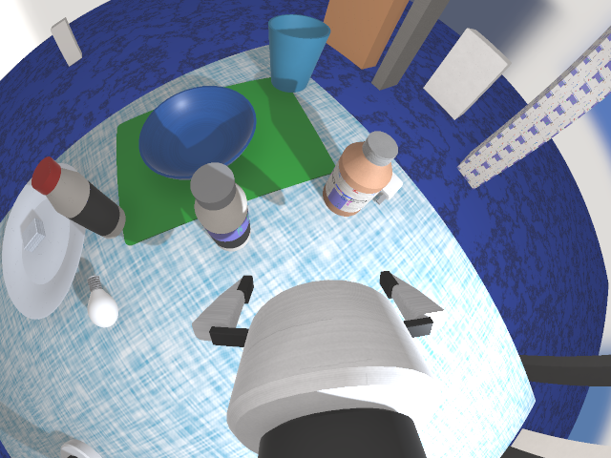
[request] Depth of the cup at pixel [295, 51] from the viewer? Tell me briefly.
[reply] The camera sees the cup at pixel [295, 51] at a depth of 24.8 cm.
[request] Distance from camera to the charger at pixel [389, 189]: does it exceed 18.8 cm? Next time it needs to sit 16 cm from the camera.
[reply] yes
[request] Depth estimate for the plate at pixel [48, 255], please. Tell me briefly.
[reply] Seen from the camera, the plate at pixel [48, 255] lies at a depth of 19.1 cm.
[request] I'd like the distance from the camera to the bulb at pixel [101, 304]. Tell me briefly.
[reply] Seen from the camera, the bulb at pixel [101, 304] lies at a depth of 17.4 cm.
